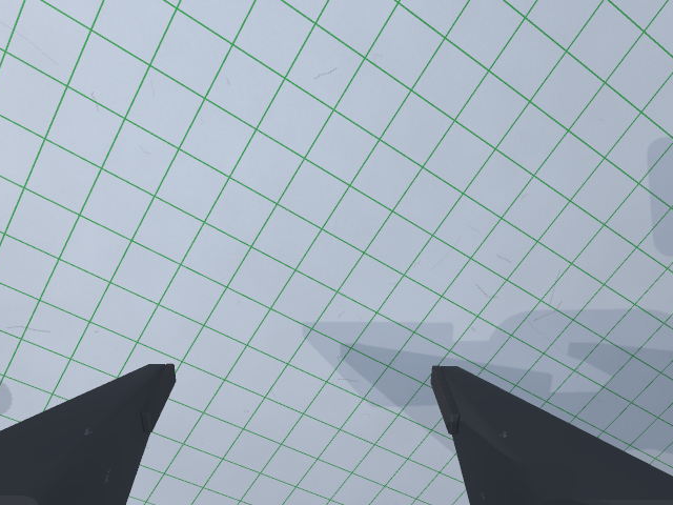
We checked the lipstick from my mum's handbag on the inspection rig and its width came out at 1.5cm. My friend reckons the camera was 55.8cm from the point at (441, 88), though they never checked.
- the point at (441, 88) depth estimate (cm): 14.7
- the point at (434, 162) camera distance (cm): 15.5
